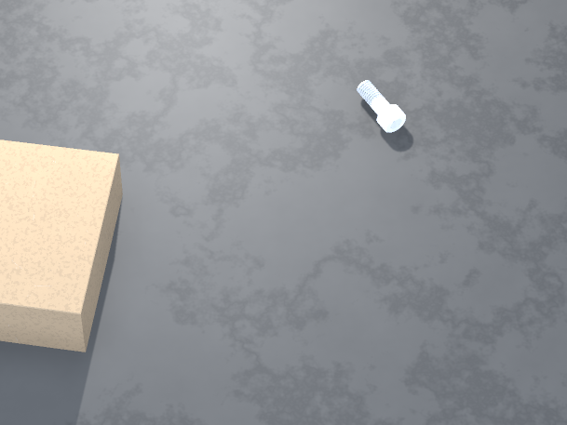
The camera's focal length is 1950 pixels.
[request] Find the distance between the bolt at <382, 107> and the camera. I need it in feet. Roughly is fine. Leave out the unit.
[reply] 6
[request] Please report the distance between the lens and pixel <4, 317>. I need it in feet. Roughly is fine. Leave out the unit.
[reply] 6
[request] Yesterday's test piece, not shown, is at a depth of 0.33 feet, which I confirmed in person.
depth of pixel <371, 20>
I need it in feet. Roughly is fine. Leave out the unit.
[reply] 6
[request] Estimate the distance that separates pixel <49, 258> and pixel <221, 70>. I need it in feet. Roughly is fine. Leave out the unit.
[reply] 1
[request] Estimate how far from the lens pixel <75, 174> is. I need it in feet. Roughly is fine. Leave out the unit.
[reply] 6
